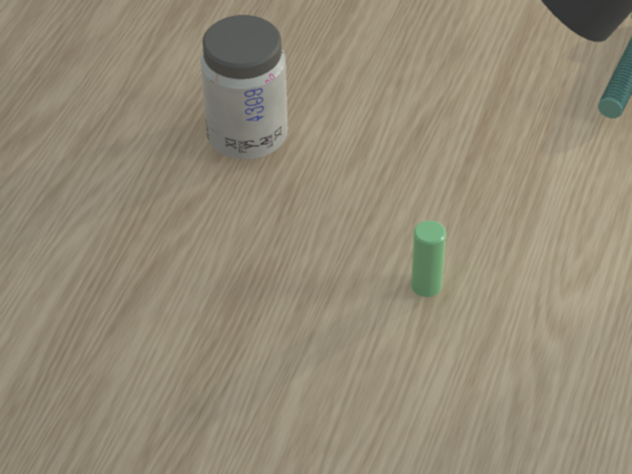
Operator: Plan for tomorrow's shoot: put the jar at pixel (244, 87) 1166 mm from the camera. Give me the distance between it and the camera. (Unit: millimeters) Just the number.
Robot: 1132
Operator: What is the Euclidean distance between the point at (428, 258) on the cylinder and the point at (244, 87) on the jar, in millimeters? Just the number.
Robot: 184
